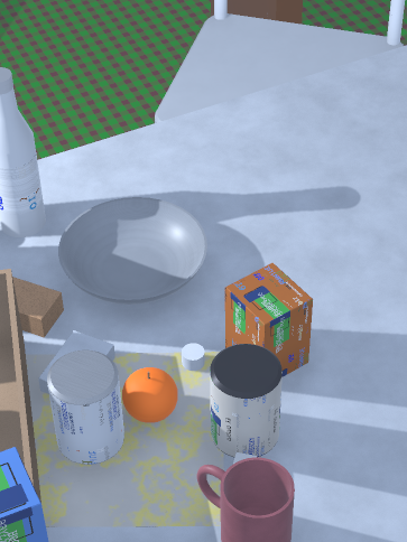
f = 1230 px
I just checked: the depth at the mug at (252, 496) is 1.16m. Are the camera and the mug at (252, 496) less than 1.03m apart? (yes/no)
No.

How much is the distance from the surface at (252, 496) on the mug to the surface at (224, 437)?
Approx. 0.07m.

